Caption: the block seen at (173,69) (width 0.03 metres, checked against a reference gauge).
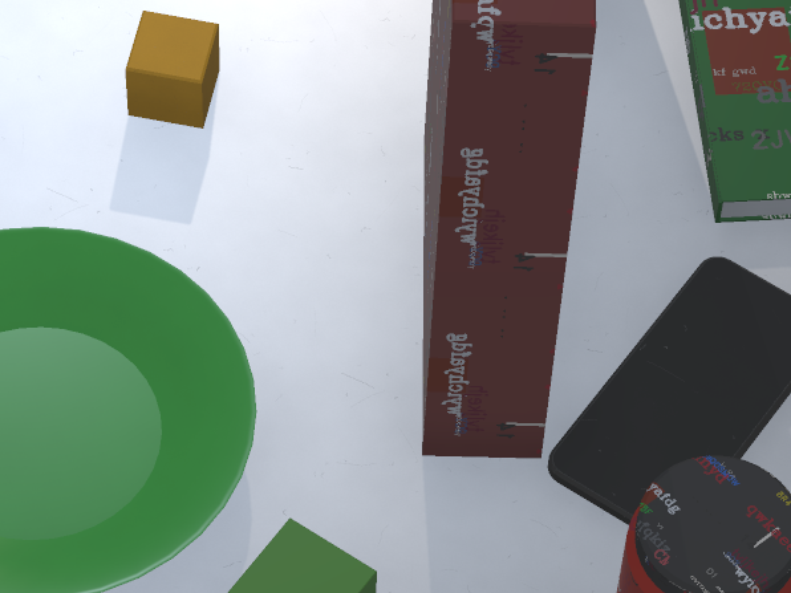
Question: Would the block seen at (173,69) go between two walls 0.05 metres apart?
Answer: Yes.

